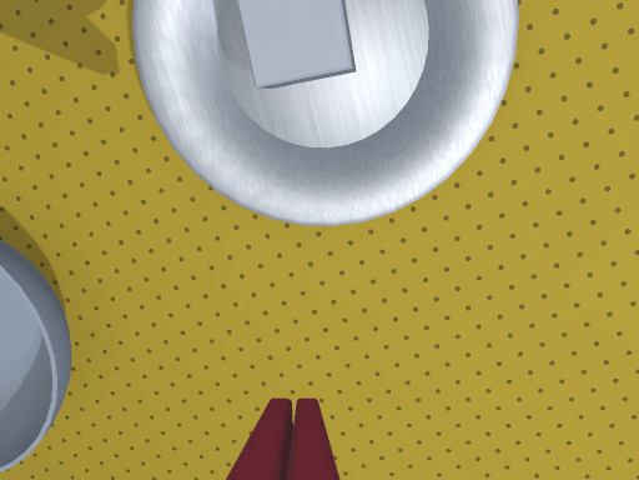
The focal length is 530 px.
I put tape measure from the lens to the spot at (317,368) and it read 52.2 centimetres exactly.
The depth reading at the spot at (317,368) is 52.2 centimetres.
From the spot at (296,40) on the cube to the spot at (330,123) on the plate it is 9.5 centimetres.
